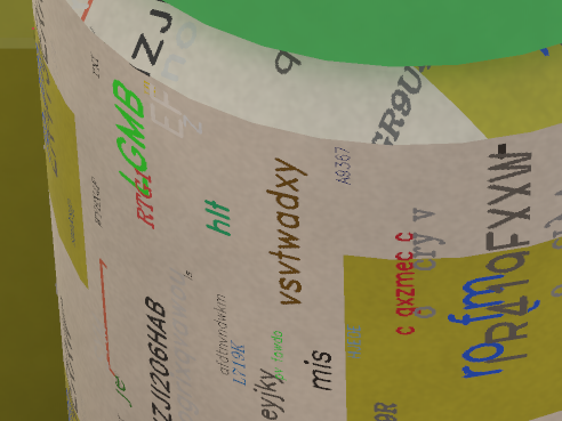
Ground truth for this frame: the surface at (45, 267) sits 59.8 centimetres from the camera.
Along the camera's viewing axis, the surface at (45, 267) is 59.8 centimetres out.
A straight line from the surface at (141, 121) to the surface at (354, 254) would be 2.6 centimetres long.
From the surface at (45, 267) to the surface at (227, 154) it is 11.1 centimetres.
